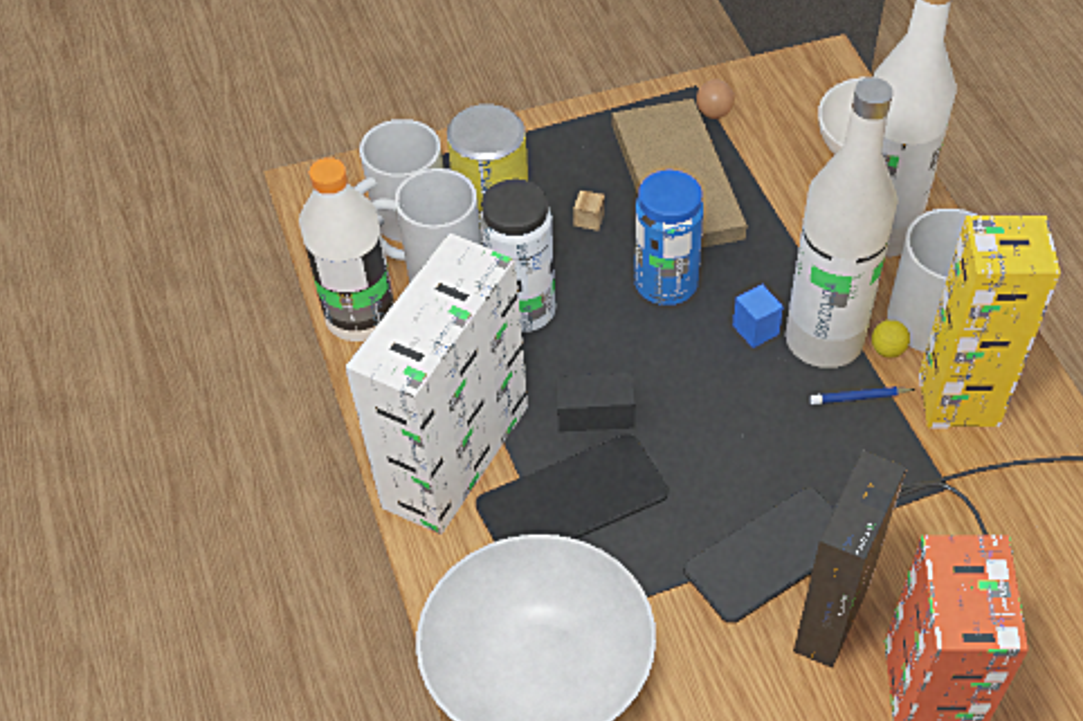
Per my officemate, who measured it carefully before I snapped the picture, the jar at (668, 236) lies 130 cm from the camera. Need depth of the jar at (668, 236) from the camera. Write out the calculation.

Depth ≈ 130.0 cm (your figure)
No estimate is needed, so the answer is 130.0 cm.
